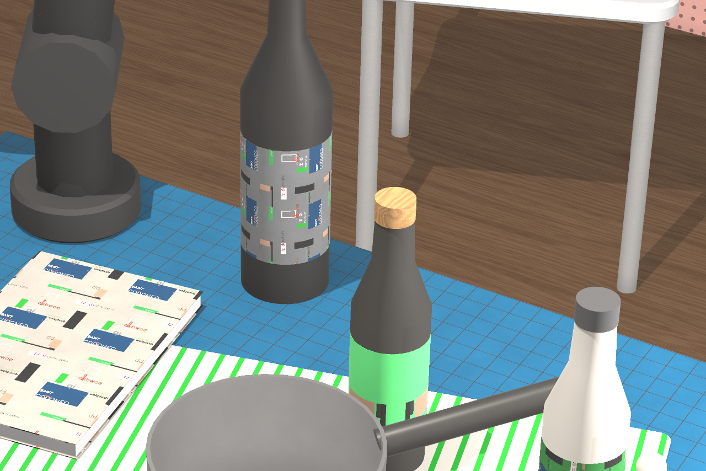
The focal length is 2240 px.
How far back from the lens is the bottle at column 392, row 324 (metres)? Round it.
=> 1.6
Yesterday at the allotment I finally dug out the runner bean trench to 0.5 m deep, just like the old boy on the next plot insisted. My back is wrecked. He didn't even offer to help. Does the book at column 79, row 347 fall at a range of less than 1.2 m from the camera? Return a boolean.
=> False
